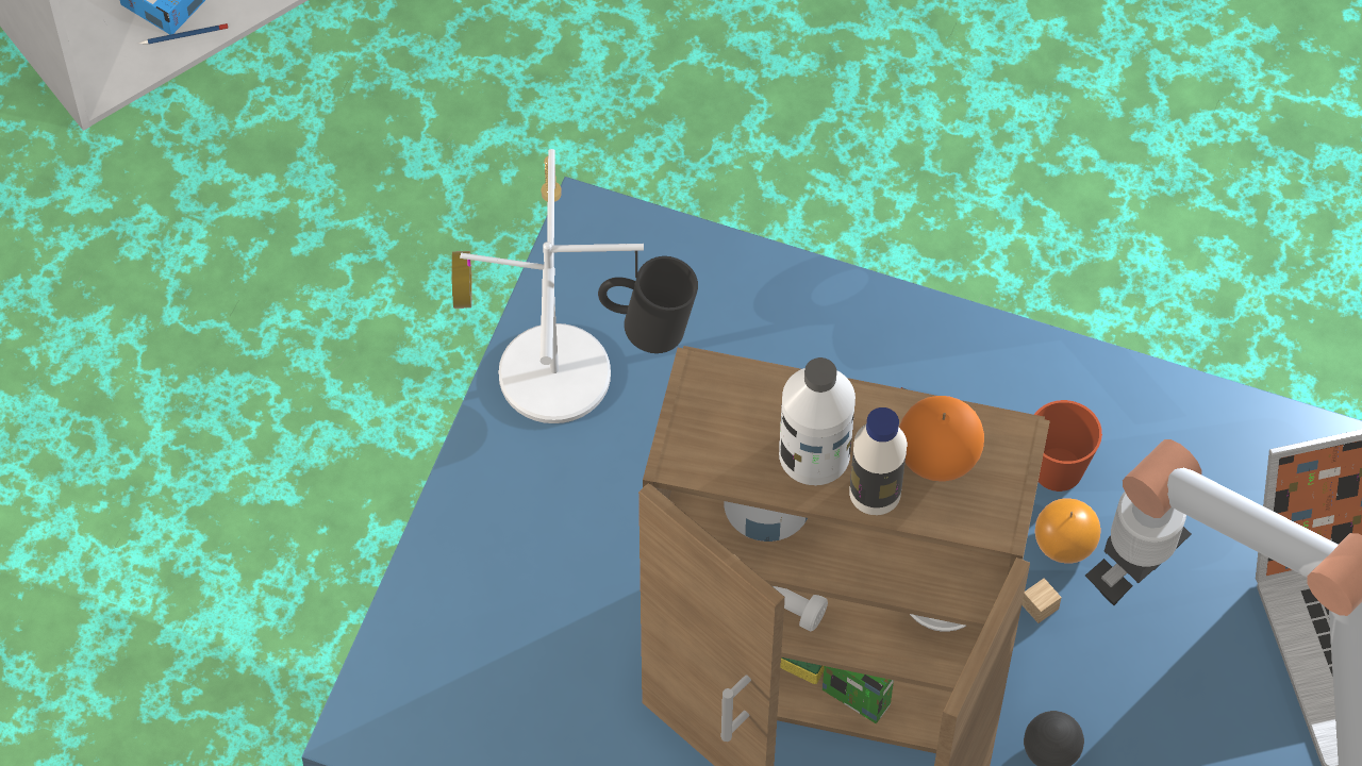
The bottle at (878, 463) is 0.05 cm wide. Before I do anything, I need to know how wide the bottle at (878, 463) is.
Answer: It looks closer to 0.05 metres, so I'd double-check that 0.05 cm.
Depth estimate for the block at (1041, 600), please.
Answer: about 3.79 metres
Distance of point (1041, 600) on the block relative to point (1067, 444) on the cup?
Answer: about 0.21 metres
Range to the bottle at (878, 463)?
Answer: about 3.24 metres
